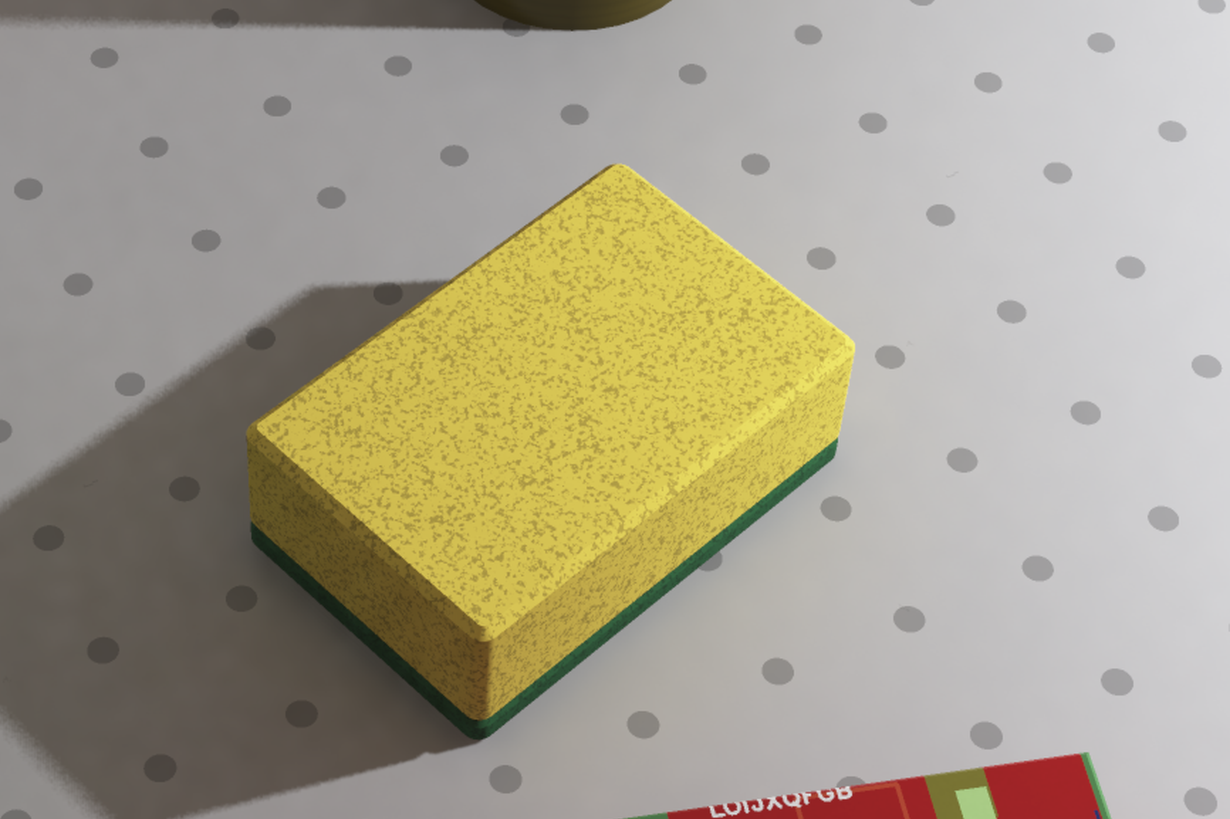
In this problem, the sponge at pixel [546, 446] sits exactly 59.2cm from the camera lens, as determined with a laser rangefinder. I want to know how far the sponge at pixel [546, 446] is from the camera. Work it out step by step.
Distance from the camera = 59.2 cm (as stated)
No estimate is needed, so the answer is 59.2 cm.
